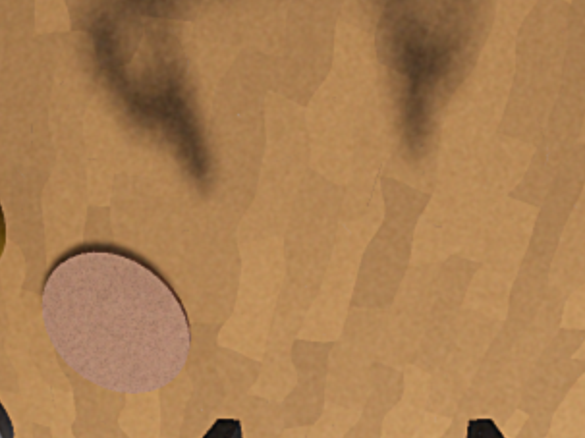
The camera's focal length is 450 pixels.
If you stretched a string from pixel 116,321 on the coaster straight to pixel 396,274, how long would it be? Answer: 15 cm
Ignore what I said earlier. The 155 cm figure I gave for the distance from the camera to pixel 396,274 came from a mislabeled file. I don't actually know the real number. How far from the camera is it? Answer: 22 cm
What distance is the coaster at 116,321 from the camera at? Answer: 23 cm
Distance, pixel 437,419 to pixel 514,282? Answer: 10 cm
